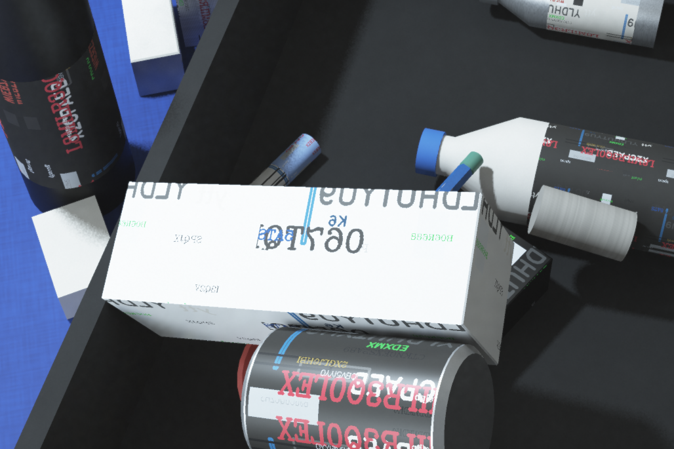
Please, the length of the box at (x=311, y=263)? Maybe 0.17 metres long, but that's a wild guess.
0.215 metres

